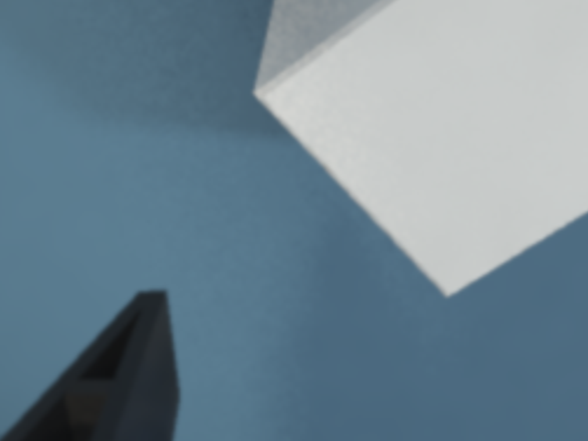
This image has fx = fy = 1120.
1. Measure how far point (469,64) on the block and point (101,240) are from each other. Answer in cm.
Measured in 3D, the distance from point (469,64) on the block to point (101,240) is 11 centimeters.
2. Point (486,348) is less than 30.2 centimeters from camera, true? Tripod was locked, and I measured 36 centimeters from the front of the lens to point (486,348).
Nope
